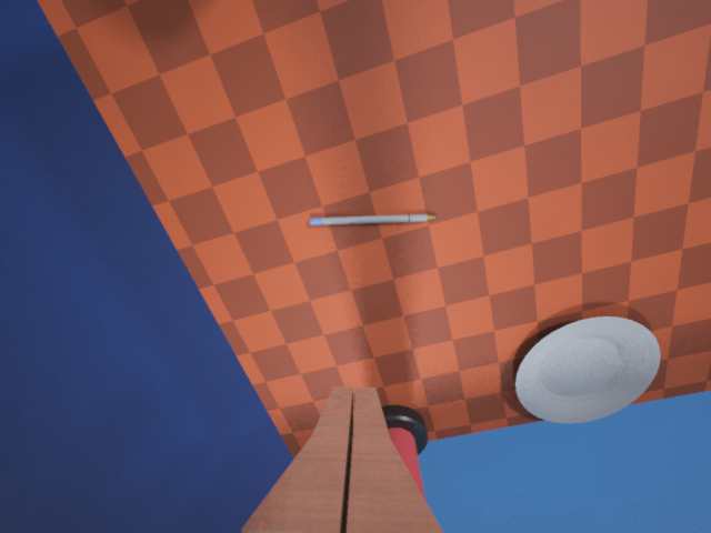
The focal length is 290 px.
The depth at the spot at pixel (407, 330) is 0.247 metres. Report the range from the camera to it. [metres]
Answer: 0.247 metres
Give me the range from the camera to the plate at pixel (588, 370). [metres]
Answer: 0.255 metres
